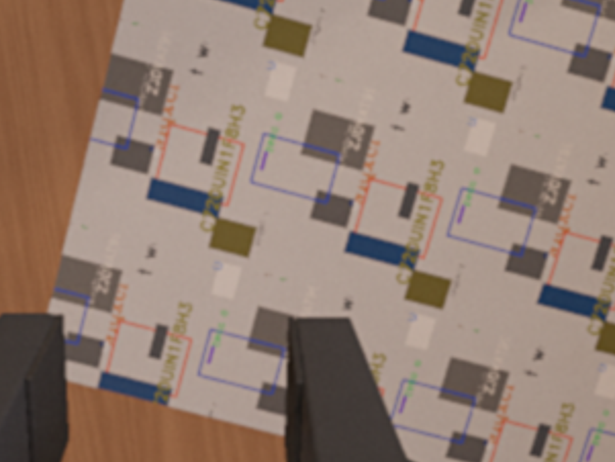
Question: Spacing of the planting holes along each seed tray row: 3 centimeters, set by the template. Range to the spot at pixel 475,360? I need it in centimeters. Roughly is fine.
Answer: 38

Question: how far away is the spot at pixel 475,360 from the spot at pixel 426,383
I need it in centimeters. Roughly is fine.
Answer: 2

